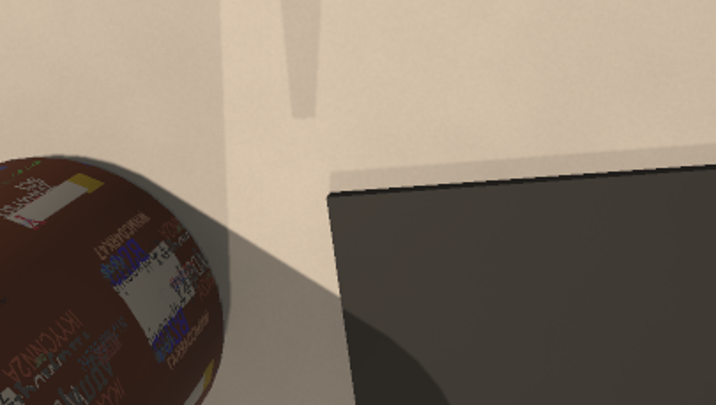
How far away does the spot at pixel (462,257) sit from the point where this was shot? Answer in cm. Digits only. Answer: 18.3
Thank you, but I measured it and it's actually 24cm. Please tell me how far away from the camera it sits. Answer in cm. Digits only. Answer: 24
